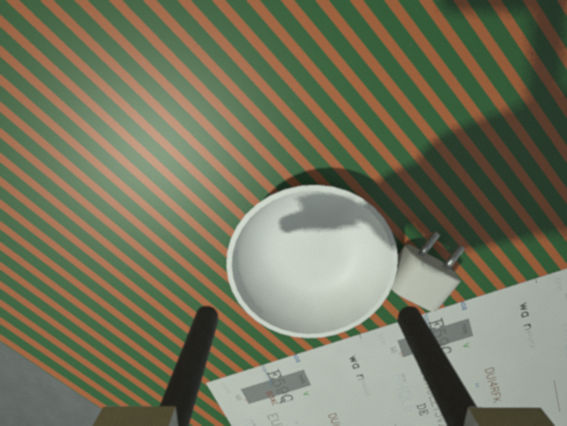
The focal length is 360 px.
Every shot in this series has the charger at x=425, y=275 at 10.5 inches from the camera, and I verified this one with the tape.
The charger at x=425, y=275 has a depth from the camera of 10.5 inches.
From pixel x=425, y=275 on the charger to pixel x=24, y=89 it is 12.7 inches.
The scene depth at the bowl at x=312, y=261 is 11.6 inches.
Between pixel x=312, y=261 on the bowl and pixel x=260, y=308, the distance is 2.2 inches.
